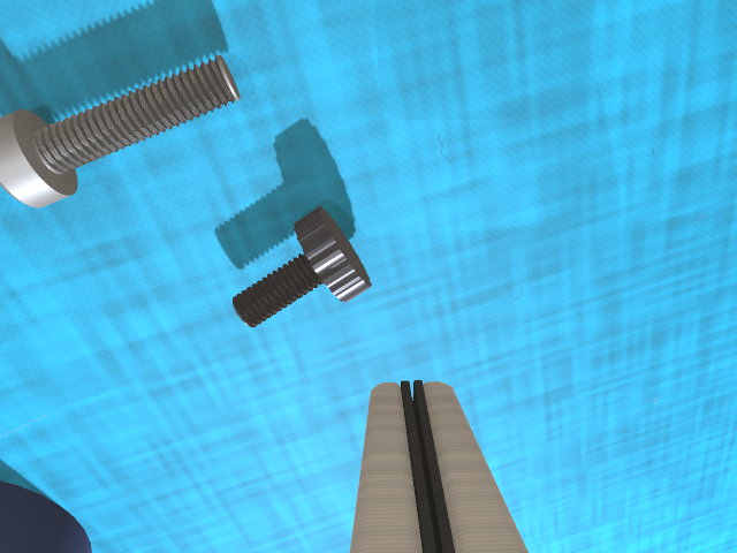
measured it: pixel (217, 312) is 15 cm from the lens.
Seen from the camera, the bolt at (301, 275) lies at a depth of 13 cm.
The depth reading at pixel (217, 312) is 15 cm.
